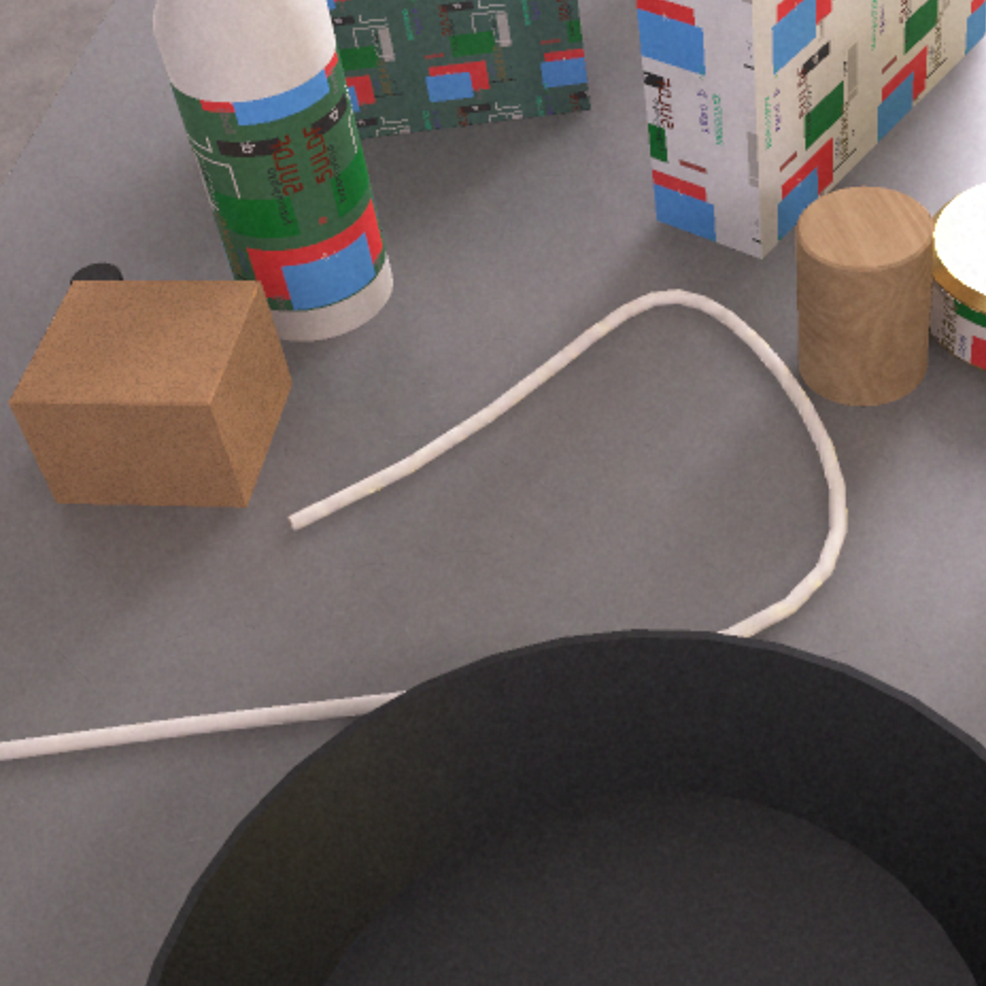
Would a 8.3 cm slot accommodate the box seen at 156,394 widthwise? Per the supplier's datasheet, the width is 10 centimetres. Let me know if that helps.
nope
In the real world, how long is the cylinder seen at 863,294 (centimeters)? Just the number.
7.8
